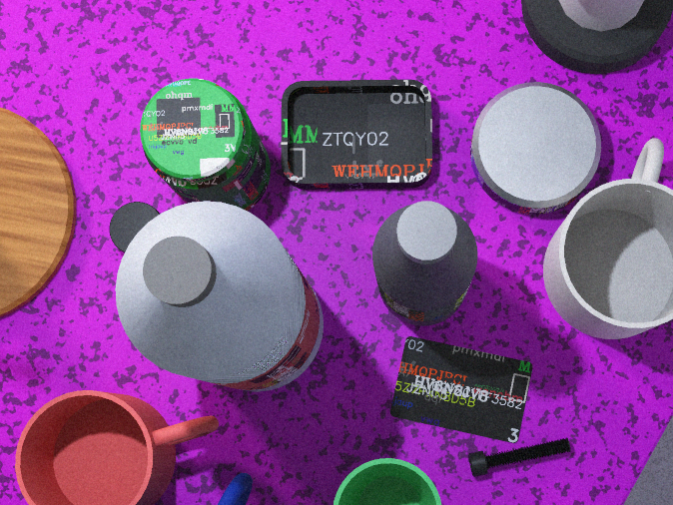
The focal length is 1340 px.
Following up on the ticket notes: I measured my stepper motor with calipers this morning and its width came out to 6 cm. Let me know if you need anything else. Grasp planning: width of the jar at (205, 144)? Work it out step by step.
Depth ~ 78.1 cm
Edge pixels: (168, 185), (244, 110)
Apparent size = sqrt((244 - 168)**2 + (185 - 110)**2) = 107 px
True size = depth * apparent size / focal length = 78.1 * 107 / 1340 = 6.2 cm
